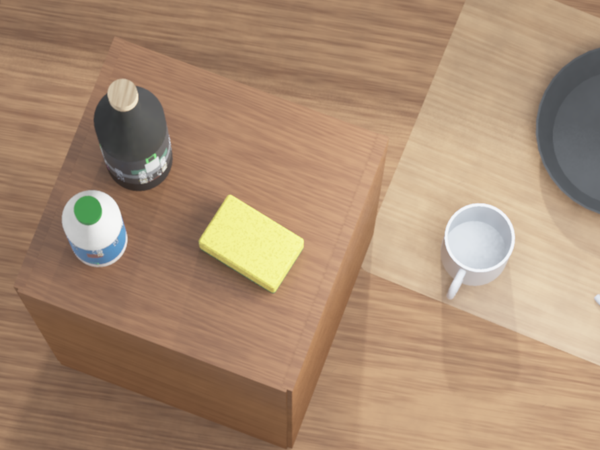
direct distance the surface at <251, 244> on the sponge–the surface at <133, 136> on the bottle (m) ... 0.23
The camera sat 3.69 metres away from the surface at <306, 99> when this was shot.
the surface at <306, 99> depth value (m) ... 3.69
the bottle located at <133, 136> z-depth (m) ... 2.84
